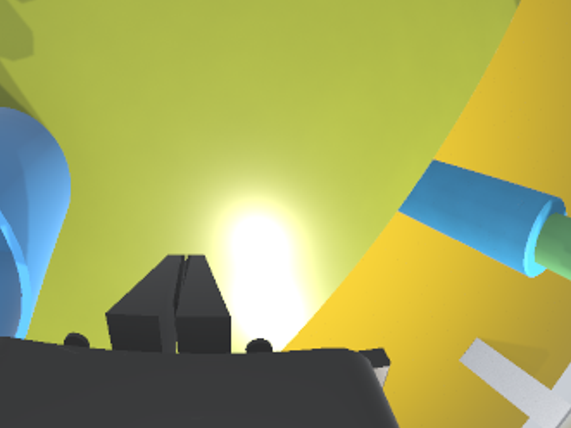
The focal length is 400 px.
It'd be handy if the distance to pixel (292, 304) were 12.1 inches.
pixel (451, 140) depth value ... 56.4 inches.
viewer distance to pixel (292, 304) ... 10.8 inches.
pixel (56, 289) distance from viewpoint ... 8.1 inches.
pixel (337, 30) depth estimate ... 8.8 inches.
